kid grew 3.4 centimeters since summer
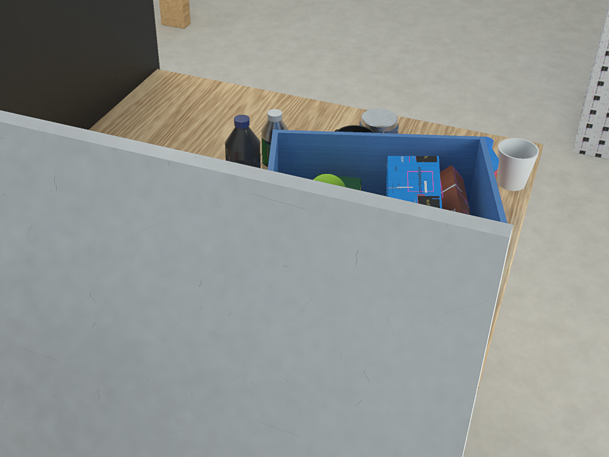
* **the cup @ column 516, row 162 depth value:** 166 centimeters
